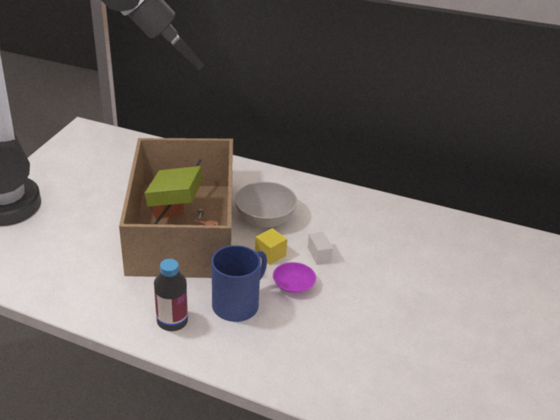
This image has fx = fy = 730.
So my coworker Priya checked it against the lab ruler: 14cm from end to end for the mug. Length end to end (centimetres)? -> 14cm
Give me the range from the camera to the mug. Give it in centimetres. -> 129cm
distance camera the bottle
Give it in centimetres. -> 127cm
